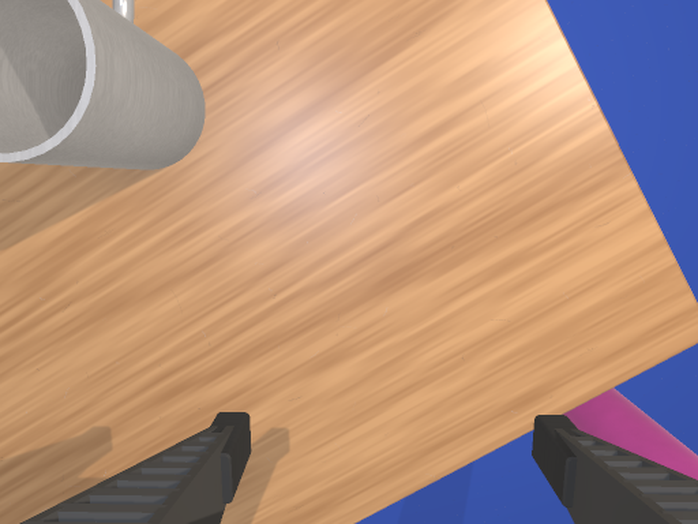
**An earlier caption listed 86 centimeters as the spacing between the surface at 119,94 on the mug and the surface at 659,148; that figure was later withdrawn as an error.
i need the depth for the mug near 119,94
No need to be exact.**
17 centimeters.

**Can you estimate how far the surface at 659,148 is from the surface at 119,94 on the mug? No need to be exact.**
134 centimeters.

